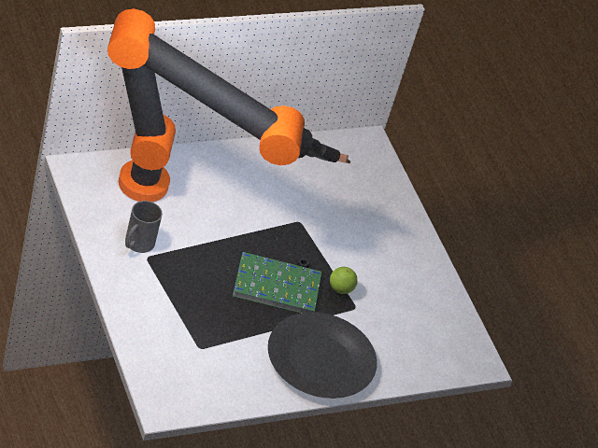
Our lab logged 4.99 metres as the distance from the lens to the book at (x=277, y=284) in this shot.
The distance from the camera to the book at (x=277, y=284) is 4.99 metres.
